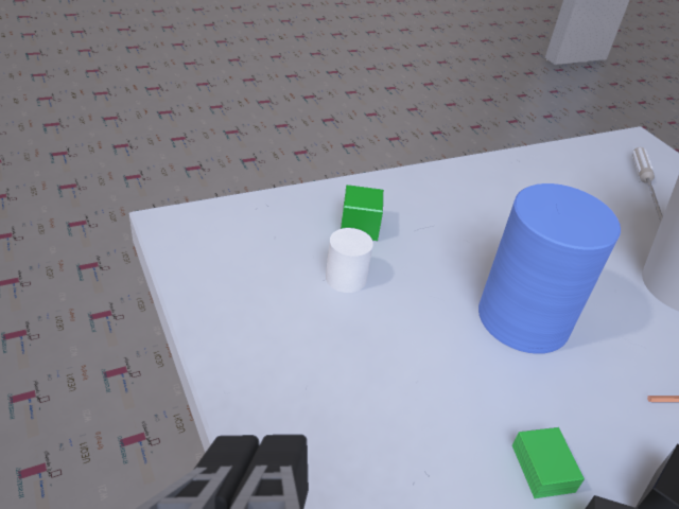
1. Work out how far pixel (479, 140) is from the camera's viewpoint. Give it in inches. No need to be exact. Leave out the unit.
89
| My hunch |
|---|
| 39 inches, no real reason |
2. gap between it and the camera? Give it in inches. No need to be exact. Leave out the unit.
89
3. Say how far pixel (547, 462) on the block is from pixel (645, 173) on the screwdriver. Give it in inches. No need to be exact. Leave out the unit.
13
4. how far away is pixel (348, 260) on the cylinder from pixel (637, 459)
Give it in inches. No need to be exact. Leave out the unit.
8
